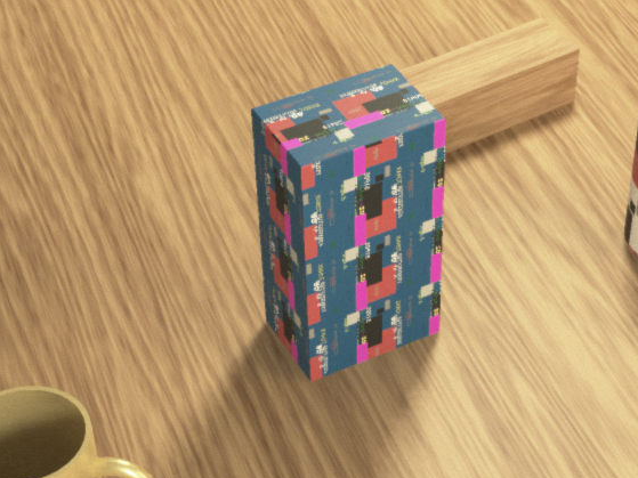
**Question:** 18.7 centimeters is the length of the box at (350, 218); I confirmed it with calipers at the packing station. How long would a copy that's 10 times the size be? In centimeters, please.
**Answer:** 187 centimeters.

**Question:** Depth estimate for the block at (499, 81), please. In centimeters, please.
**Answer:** ~120.8 centimeters.

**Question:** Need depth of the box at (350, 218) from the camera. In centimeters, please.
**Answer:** ~97.2 centimeters.

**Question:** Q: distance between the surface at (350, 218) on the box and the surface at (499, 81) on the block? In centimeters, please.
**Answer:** ~28.2 centimeters.

